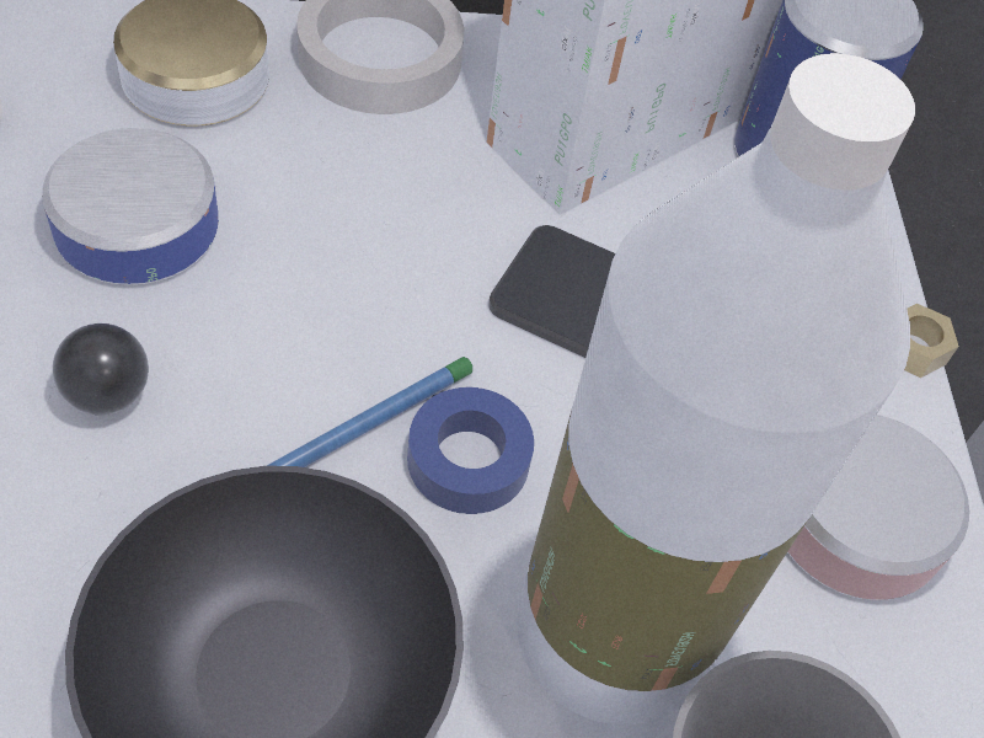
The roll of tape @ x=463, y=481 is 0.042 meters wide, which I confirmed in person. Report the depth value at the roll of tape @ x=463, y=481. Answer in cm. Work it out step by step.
True size = 4.2 cm (your figure)
Edge pixels: (408, 450), (533, 450)
Apparent size = 533 - 408 = 125 px
Focal length ≈ 1210 px
Depth = focal length * true size / apparent size = 1210 * 4.2 / 125 = 40.7 cm
